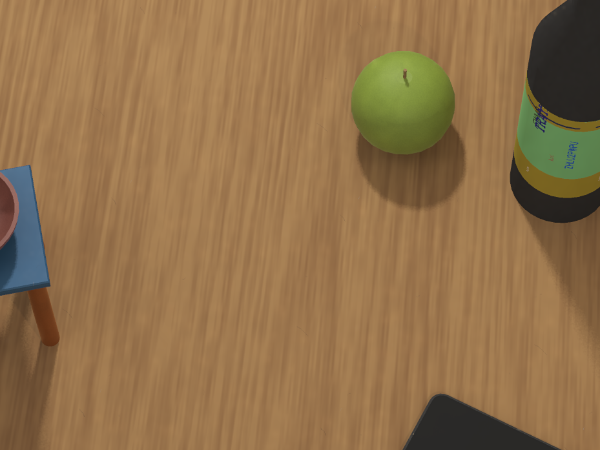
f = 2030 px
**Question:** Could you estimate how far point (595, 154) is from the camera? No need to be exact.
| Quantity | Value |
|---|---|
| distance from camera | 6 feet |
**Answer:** That's given as 6 feet.

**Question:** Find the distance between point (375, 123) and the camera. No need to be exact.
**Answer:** 6 feet.

